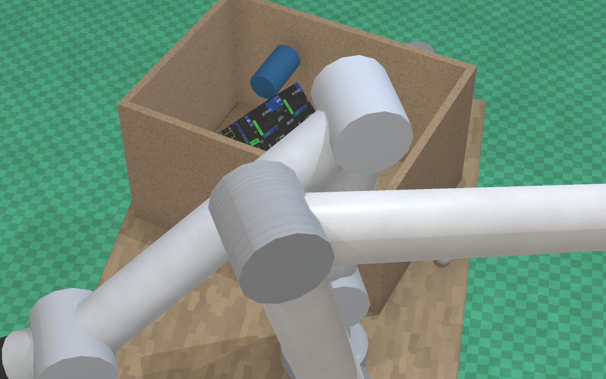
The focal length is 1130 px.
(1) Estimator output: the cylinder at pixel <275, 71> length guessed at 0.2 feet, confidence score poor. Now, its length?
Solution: 0.3 feet
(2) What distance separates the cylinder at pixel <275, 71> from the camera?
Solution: 5.4 feet
